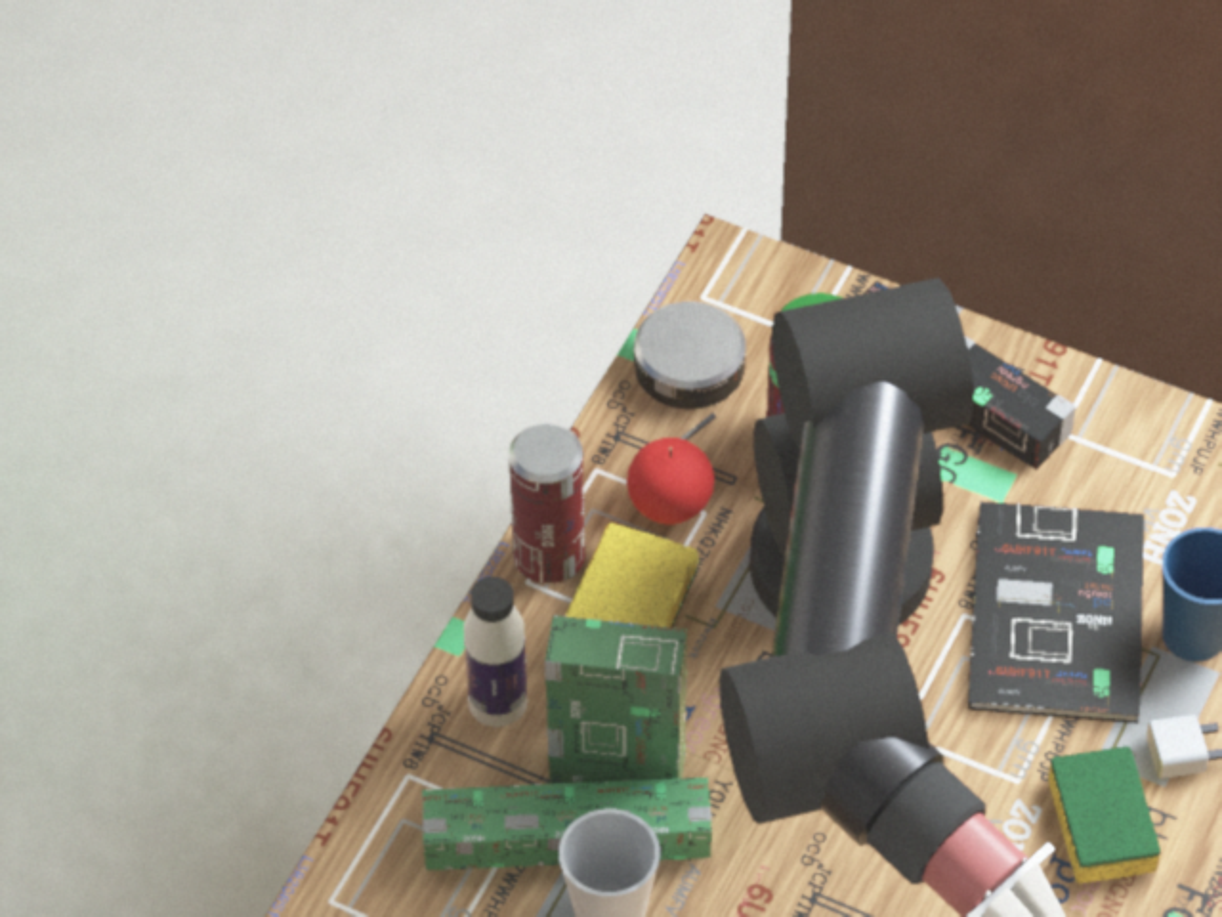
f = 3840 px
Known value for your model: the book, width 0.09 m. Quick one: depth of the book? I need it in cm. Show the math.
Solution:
Real size = 9.0 cm (from the question)
Endpoints: (975, 607), (1140, 616)
Size in pixels = √((1140 − 975)² + (616 − 607)²) = 165 px
Distance = focal length × real size ÷ size in pixels = 3840 × 9.0 ÷ 165 = 209.5 cm
